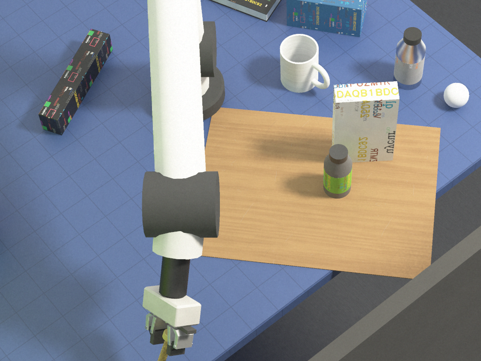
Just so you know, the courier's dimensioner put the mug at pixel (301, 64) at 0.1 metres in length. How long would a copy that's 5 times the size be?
It works out to 0.5 metres.
